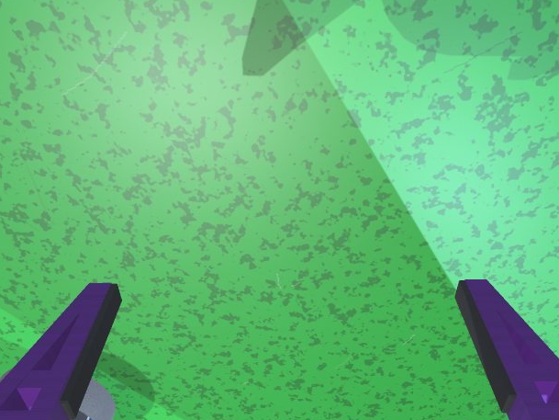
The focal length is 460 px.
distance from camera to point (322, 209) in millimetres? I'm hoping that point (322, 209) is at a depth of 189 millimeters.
Looks like 150 millimeters.

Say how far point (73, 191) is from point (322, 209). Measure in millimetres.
I'd say 80 millimeters.

